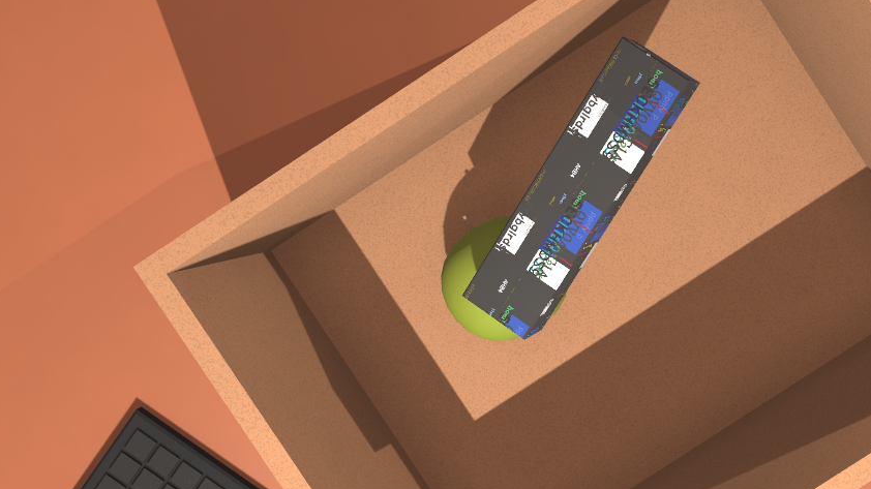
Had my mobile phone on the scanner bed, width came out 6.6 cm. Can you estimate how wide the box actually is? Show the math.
Distance ~ 69.6 cm
Edges: (542, 166), (615, 213)
Apparent size = sqrt((615 - 542)**2 + (213 - 166)**2) = 87 px
Focal length ~ 1210 px
Real size = distance * apparent size / focal length = 69.6 * 87 / 1210 = 5.0 cm
